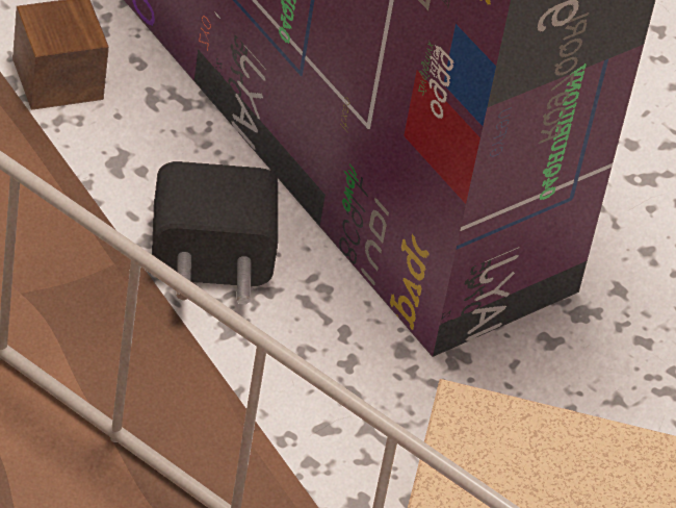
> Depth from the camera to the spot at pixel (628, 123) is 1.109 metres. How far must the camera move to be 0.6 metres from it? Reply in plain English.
That comes to 0.509 metres.
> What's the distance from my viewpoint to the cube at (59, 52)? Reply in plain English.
The scene depth at the cube at (59, 52) is 1.062 metres.
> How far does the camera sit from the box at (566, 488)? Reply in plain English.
The distance between the lens and the box at (566, 488) is 0.937 metres.
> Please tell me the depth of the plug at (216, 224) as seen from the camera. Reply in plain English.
Seen from the camera, the plug at (216, 224) lies at a depth of 1.015 metres.
